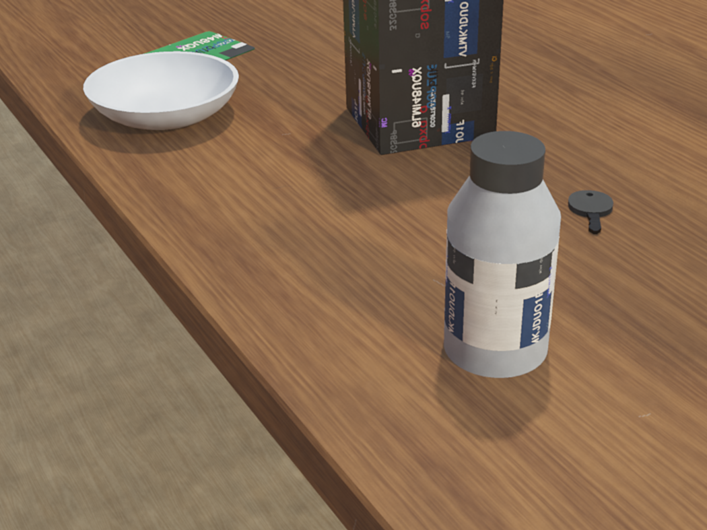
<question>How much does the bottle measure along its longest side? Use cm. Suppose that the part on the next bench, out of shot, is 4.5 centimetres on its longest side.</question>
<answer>11 centimetres</answer>
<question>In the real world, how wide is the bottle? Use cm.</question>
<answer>5 centimetres</answer>
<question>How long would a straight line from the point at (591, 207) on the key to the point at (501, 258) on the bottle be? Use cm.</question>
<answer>17 centimetres</answer>
